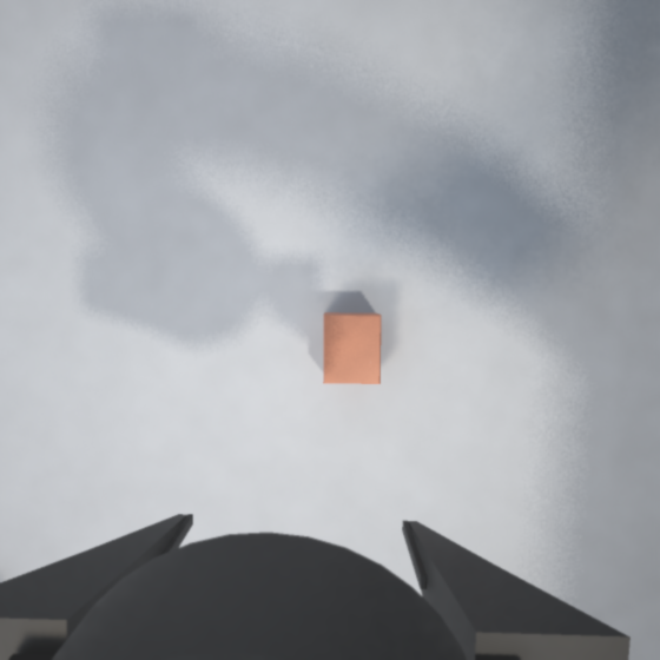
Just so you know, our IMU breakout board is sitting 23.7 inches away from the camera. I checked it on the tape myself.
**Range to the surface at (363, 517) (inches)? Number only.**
11.8

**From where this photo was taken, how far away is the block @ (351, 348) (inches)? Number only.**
10.1

